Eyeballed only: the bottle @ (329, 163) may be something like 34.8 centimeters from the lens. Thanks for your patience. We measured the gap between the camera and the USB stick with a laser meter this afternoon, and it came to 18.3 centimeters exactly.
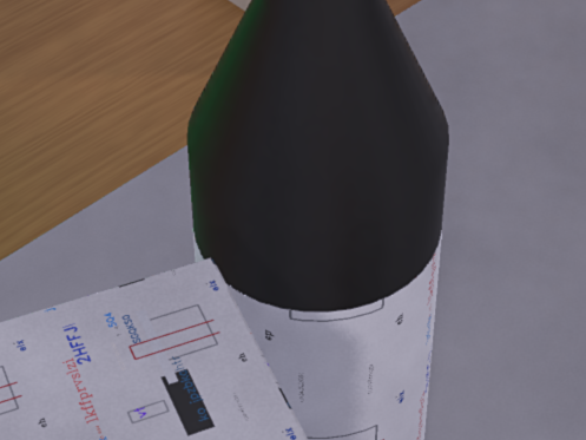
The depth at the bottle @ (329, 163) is 43.1 centimeters.
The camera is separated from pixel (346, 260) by 44.8 centimeters.
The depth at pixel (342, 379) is 48.6 centimeters.
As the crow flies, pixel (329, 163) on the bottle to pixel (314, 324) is 5.9 centimeters.
